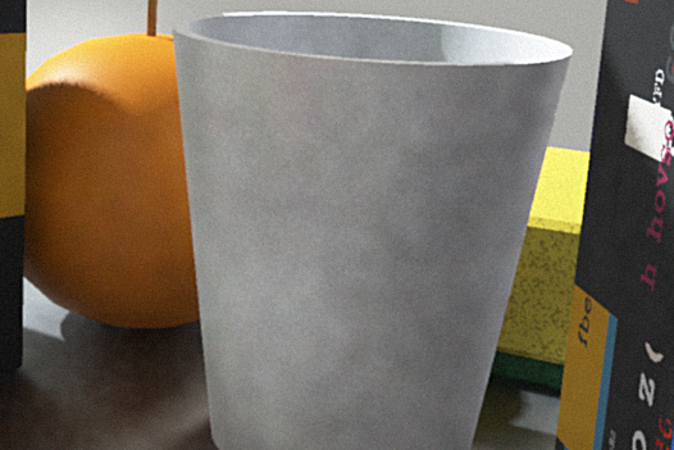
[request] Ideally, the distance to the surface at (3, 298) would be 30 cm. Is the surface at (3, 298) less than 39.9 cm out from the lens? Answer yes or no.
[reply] Yes.
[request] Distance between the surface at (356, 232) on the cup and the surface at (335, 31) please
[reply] The surface at (356, 232) on the cup and the surface at (335, 31) are 7.5 cm apart.
